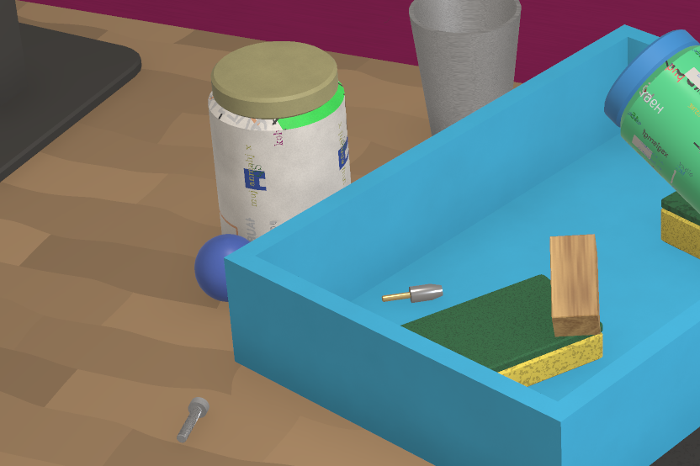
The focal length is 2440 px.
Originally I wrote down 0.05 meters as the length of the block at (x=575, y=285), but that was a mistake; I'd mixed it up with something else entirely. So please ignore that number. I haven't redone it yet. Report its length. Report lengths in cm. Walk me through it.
Distance: about 144.5 cm
Edge pixels: (572, 235), (576, 334)
Size in pixels = sqrt((576 - 572)^2 + (334 - 235)^2) = 99 px
Real size = distance * size in pixels / focal length = 144.5 * 99 / 2440 = 5.9 cm
